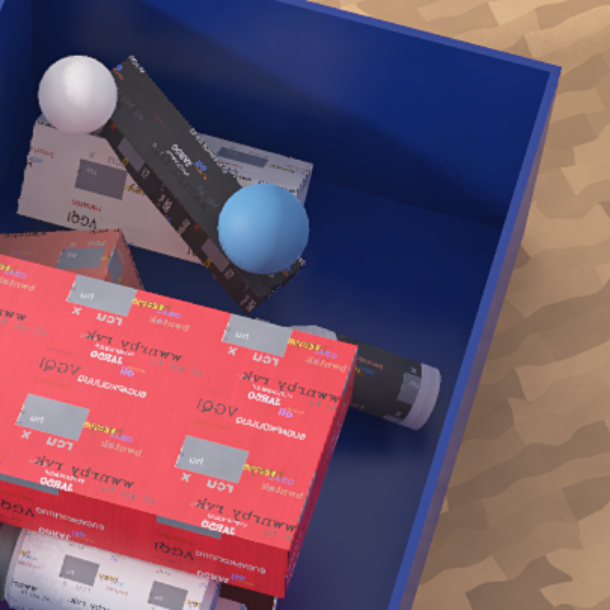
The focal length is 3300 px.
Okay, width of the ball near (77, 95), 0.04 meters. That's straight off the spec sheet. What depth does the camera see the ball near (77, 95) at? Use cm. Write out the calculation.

Real size = 4.0 cm (as stated)
Endpoints: (39, 94), (116, 94)
Size in pixels = 116 − 39 = 77 px
Distance from the camera = focal length × real size ÷ size in pixels = 3300 × 4.0 ÷ 77 = 171.4 cm
